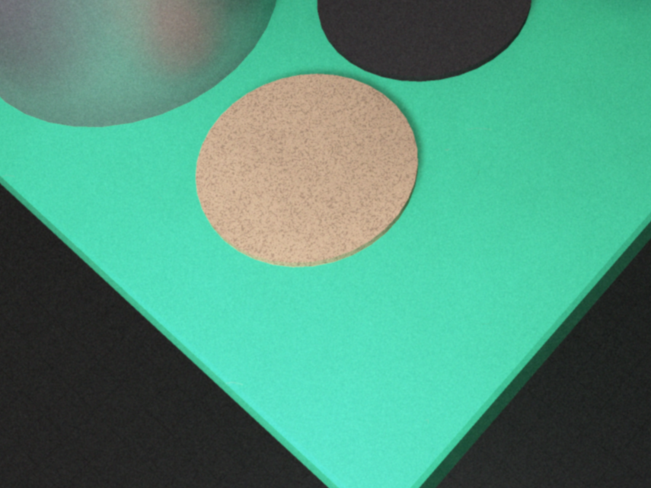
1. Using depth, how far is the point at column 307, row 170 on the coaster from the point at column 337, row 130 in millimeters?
24
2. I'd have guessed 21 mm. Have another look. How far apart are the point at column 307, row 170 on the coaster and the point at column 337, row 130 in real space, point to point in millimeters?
24
